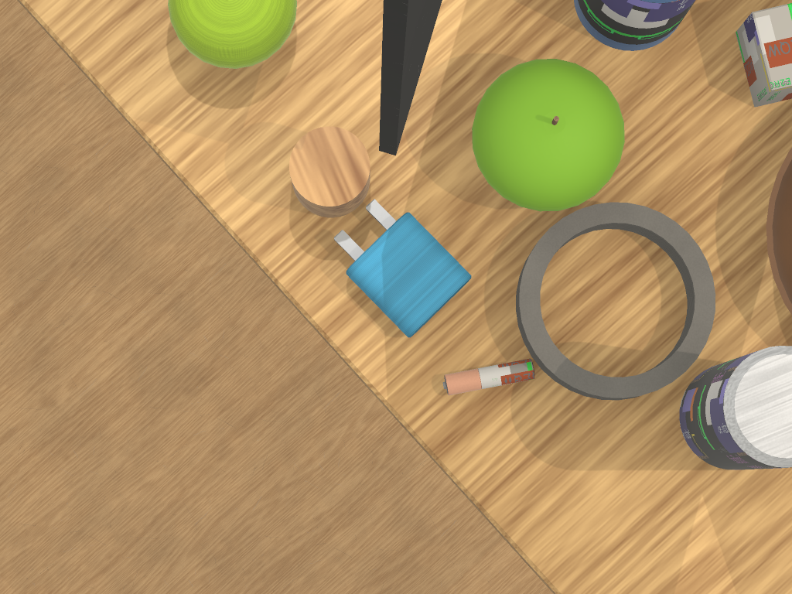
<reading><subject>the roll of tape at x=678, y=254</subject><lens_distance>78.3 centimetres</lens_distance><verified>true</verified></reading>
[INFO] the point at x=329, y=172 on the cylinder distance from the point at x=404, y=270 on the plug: 4.8 centimetres
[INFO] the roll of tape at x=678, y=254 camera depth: 78.3 centimetres
